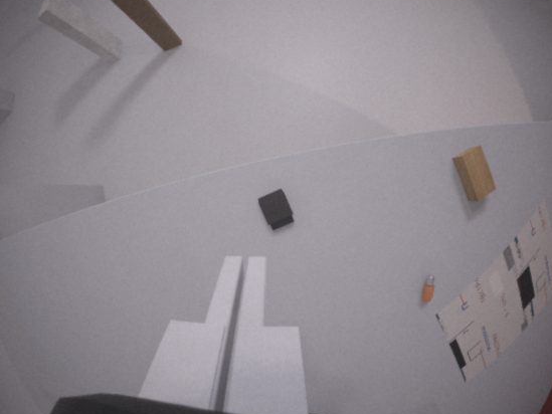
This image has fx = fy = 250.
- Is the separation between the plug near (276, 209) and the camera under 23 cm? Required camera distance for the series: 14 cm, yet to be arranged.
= No.
